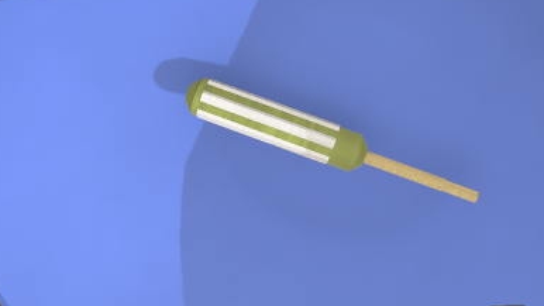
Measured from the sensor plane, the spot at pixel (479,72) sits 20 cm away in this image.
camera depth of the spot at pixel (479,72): 20 cm
